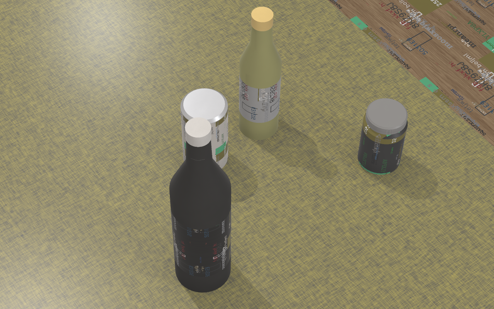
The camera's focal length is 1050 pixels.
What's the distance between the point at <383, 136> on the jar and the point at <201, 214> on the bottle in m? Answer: Approx. 0.33m.
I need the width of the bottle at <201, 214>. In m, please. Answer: Approx. 0.07m.
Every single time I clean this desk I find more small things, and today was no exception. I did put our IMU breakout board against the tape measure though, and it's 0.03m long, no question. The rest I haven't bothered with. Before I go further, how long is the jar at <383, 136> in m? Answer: Approx. 0.12m.
